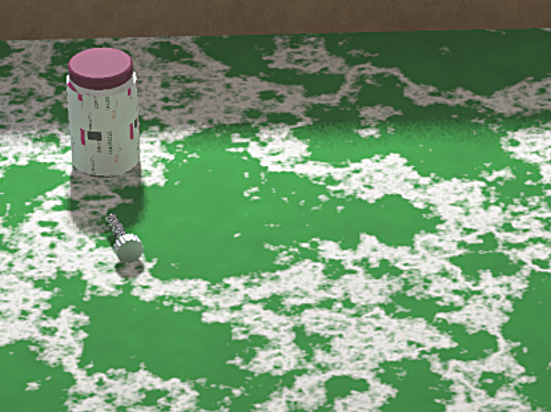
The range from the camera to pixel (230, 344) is 264 cm.
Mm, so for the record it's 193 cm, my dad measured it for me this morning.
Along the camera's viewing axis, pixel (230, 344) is 193 cm out.
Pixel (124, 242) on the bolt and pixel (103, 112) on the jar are 13 cm apart.
